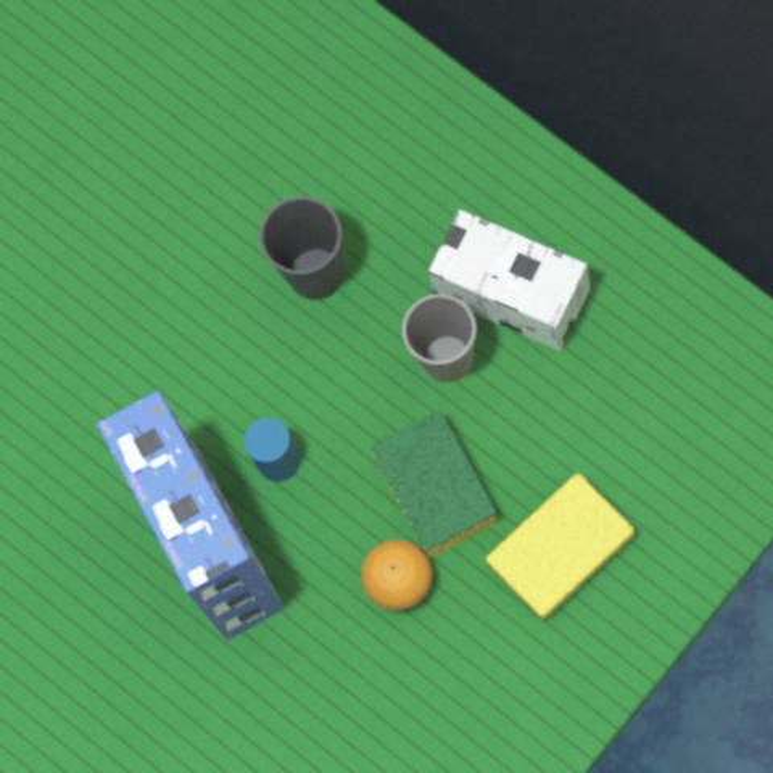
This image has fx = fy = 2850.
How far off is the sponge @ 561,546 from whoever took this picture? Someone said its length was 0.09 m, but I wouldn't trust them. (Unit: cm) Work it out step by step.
Real size ≈ 11.6 cm
Edge pixels: (514, 590), (608, 502)
Size in the image = √((608 - 514)² + (590 - 502)²) = 129 px
Distance = focal length × real size / size in the image = 2850 × 11.6 / 129 = 256.3 cm
